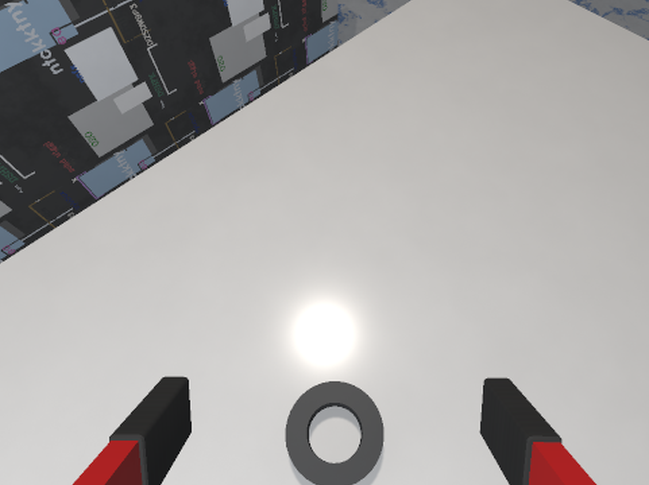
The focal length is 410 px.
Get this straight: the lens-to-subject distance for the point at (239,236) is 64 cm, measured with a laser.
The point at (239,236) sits 64 cm from the camera.
